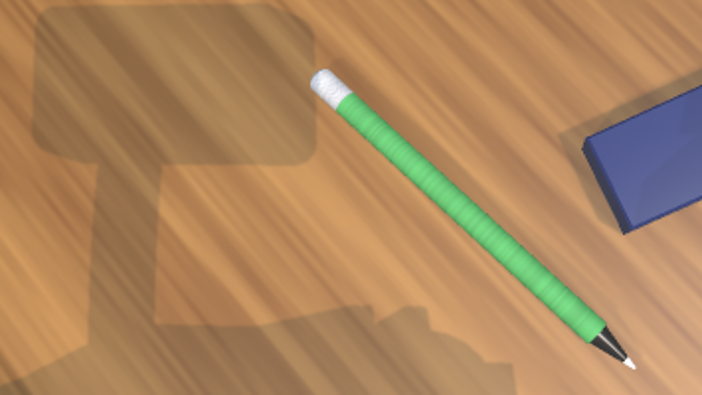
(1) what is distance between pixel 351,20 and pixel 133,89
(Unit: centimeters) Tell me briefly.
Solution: Around 6.6 cm, point to point.
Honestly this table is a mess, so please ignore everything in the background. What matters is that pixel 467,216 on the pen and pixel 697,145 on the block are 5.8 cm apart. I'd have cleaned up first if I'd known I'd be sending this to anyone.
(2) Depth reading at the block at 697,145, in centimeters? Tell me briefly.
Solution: Depth: 15.6 cm.
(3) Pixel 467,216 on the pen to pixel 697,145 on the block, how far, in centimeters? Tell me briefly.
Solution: From what you told me, 5.8 cm.
